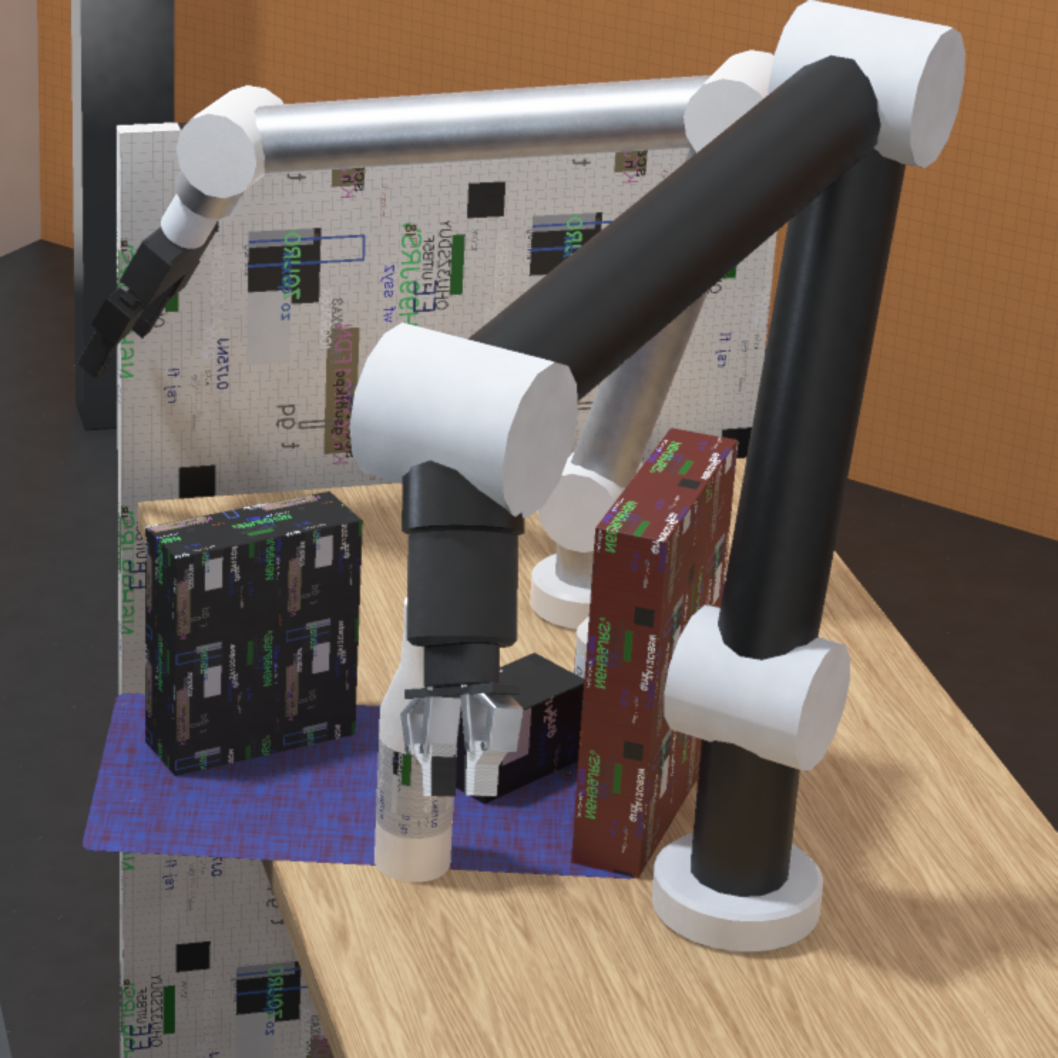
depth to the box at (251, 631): 8.4 feet
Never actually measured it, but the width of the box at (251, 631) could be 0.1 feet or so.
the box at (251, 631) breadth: 0.6 feet
